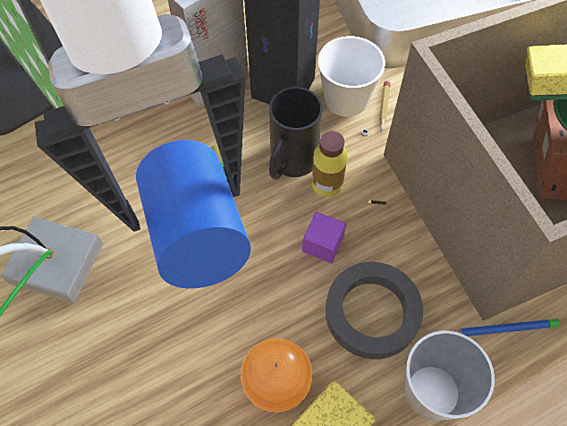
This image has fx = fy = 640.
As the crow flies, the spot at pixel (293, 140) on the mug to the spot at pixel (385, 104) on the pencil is 19.3 cm.
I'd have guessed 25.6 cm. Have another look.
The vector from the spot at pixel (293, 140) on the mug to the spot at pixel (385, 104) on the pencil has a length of 19.3 cm.
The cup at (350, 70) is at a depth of 92.1 cm.
